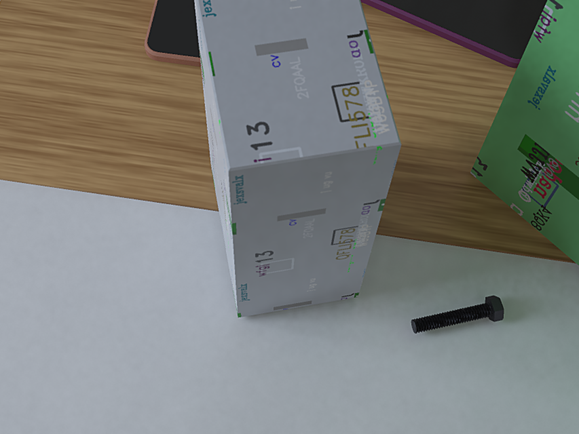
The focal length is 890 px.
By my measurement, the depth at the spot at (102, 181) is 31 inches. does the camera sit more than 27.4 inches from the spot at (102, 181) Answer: Yes.
